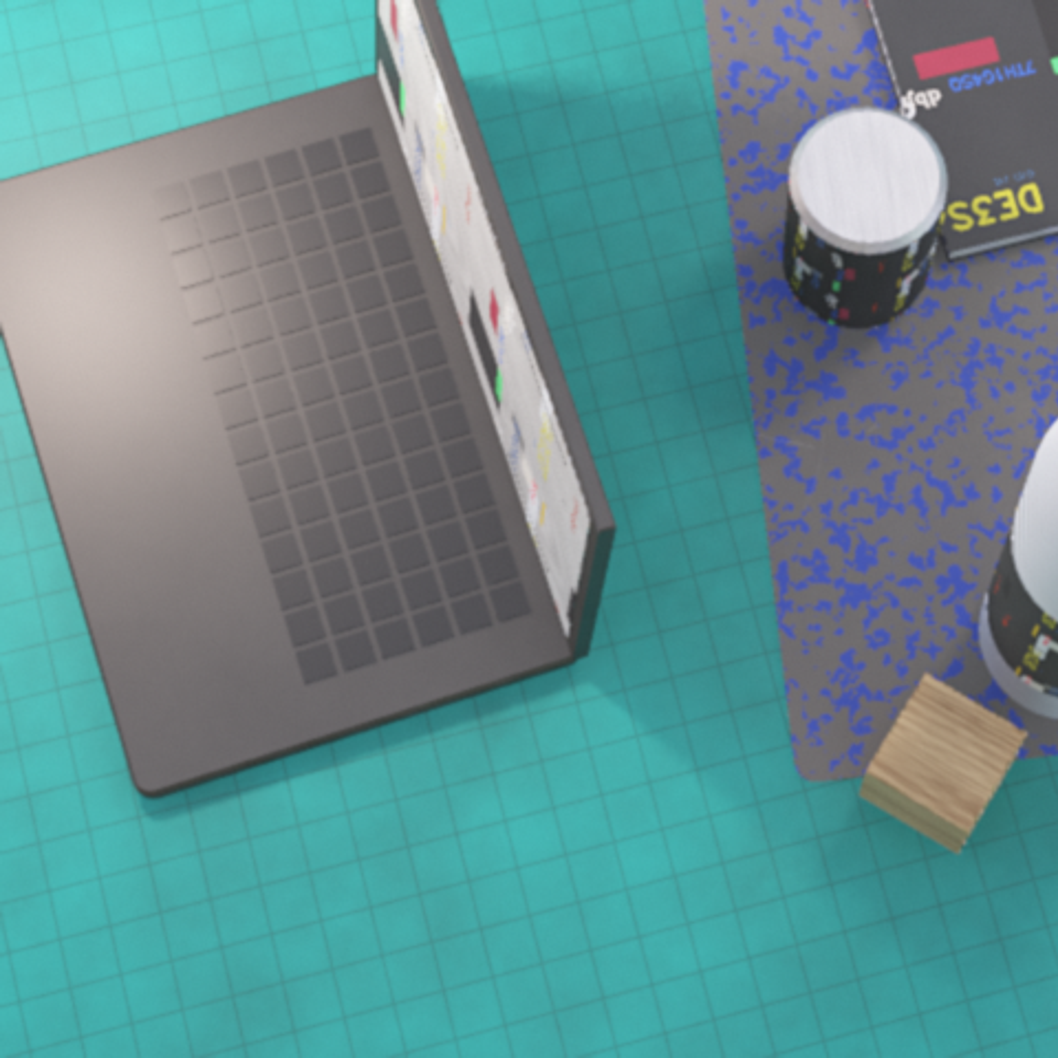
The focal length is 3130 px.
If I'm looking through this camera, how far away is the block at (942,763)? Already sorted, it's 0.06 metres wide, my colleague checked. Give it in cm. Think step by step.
True size: about 6.0 cm (as stated)
Opposite edges: (889, 732), (993, 794)
Size in pixels = sqrt((993 - 889)^2 + (794 - 732)^2) = 121 px
Depth = focal length * true size / size in pixels = 3130 * 6.0 / 121 = 155.2 cm
